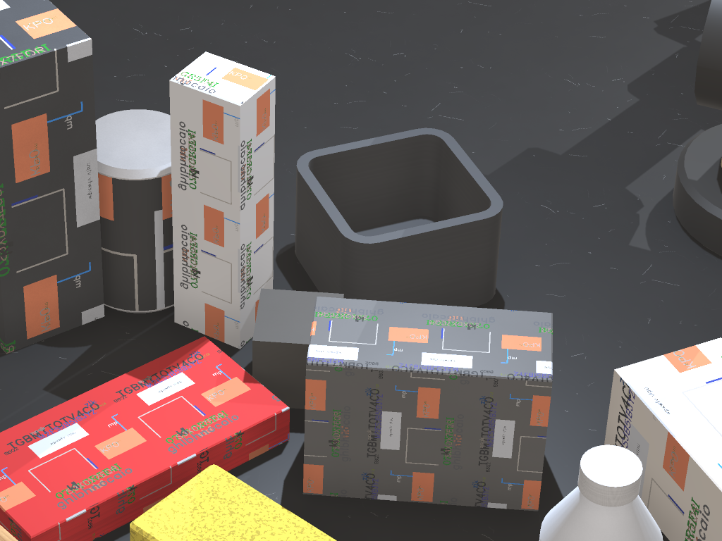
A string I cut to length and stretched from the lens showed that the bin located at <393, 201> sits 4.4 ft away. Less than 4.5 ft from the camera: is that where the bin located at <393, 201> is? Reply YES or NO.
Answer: YES
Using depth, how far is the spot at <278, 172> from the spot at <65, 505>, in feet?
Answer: 1.1 ft
